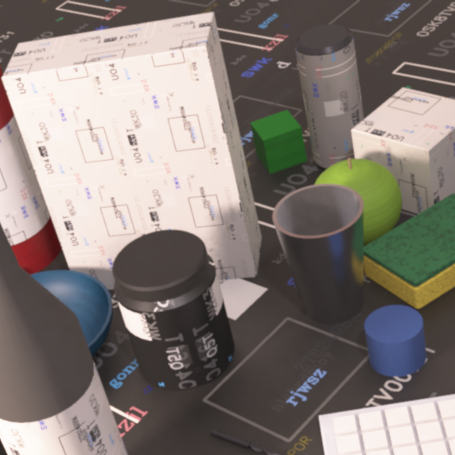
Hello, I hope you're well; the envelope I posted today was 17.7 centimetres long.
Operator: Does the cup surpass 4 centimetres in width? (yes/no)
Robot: yes
